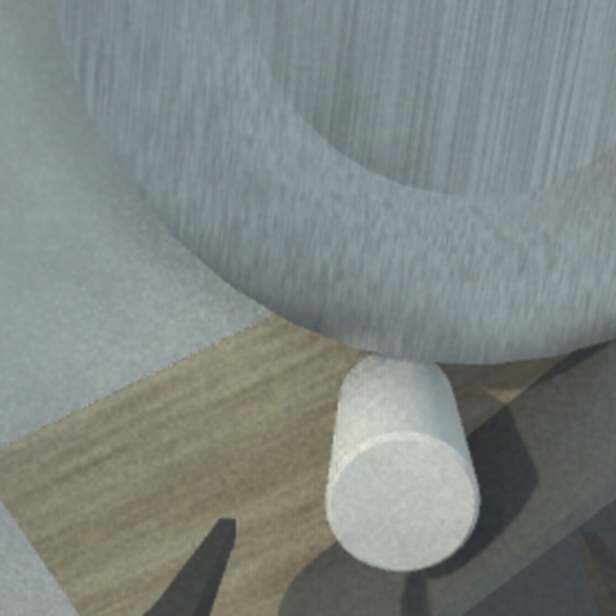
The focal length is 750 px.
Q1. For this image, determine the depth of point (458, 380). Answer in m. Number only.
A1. 0.242

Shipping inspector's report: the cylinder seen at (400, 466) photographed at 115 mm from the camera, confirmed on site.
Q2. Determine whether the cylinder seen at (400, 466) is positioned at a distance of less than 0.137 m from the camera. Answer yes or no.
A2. yes

